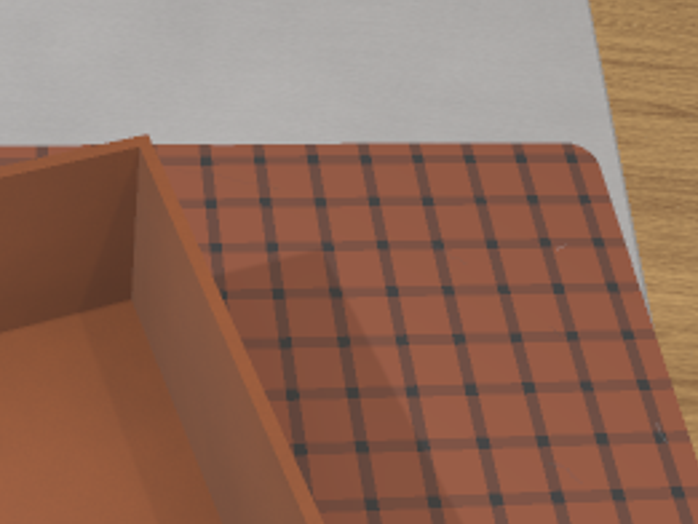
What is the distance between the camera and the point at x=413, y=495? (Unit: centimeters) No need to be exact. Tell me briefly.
I'd estimate 26 cm.
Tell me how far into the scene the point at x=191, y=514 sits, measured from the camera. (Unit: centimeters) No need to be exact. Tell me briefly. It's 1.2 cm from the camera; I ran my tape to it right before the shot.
About 24 cm, going by the photo. Is 1.2 cm a typo?
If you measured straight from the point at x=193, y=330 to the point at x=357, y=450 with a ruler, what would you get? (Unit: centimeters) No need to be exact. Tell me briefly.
Roughly 6 cm.
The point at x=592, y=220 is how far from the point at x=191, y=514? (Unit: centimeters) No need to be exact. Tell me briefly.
Approximately 14 cm.
